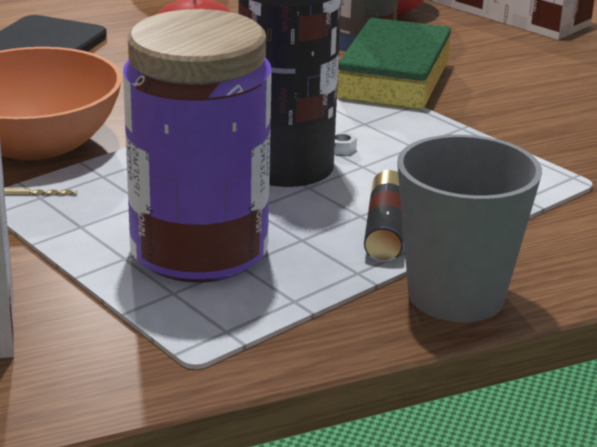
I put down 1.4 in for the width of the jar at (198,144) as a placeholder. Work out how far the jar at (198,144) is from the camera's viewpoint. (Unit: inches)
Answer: 25.1
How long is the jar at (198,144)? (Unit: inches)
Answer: 5.6
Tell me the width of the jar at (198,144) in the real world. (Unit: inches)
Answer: 2.9
